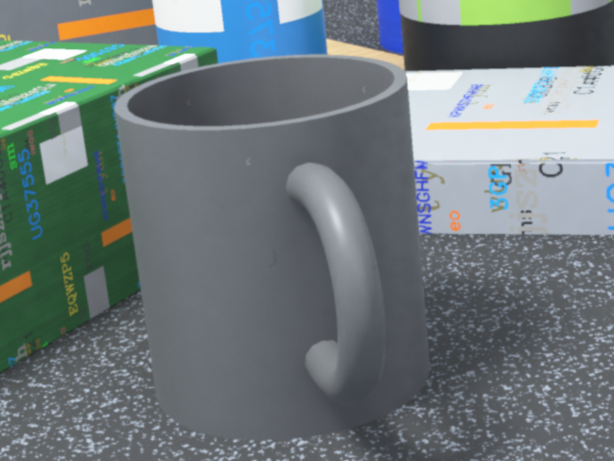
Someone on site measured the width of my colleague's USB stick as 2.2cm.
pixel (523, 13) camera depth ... 57cm.
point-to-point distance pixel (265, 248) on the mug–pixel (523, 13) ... 27cm.
